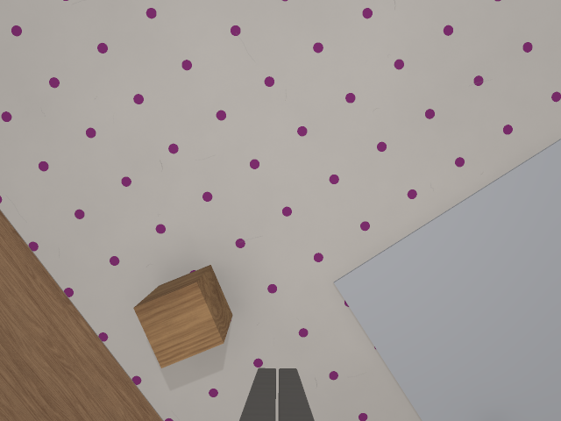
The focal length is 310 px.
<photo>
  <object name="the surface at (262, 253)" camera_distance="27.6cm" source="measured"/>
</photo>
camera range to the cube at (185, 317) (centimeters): 22.7
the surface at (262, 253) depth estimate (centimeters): 27.6
